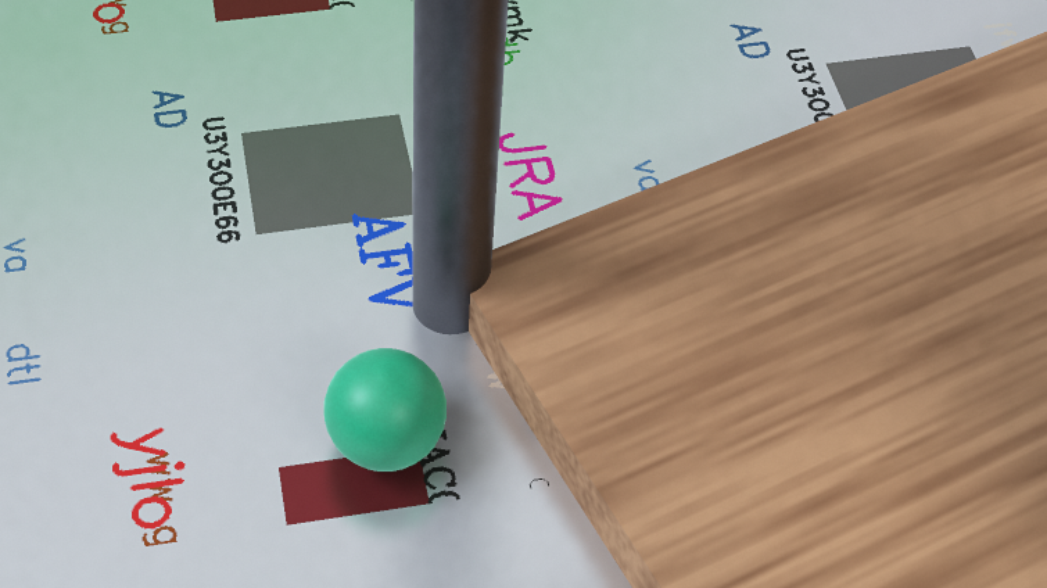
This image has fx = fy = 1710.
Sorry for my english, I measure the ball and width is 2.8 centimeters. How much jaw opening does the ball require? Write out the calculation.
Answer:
True size ≈ 2.8 cm (as stated)
There's nothing to calculate: the width is 2.8 cm.
